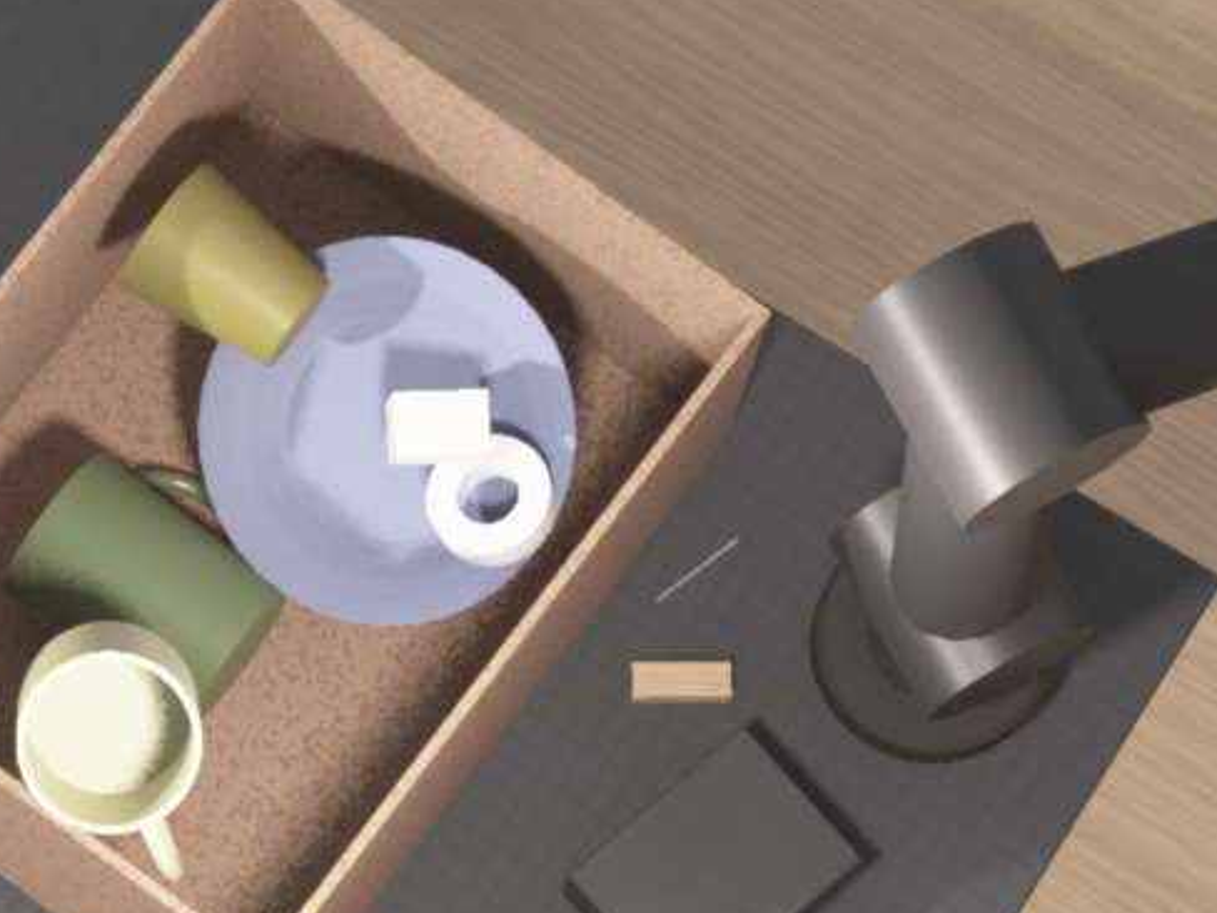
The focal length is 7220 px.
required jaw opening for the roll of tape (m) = 0.06
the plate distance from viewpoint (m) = 3.53
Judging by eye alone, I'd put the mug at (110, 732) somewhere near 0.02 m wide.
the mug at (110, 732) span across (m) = 0.09
